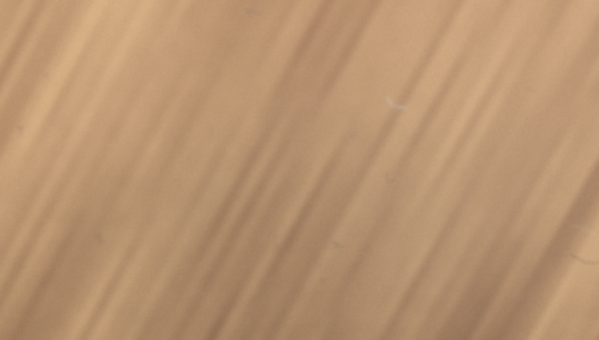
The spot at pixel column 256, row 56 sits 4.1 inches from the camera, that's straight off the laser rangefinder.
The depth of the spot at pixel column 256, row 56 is 4.1 inches.
